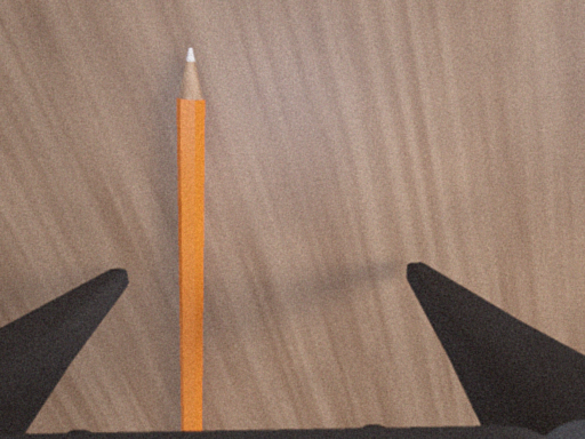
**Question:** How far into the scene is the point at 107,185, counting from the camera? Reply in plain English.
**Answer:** The distance between the lens and the point at 107,185 is 4.5 inches.

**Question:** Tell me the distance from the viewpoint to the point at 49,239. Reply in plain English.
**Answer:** The camera sees the point at 49,239 at a depth of 4.7 inches.

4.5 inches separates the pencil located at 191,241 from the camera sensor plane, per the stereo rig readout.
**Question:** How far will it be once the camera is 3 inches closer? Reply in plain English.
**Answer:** Going by the figure you gave, it's 1.5 inches.

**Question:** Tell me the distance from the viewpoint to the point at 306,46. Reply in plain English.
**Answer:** The scene depth at the point at 306,46 is 4.1 inches.

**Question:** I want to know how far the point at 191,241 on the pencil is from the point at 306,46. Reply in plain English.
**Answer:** Between the point at 191,241 on the pencil and the point at 306,46, the distance is 2.4 inches.

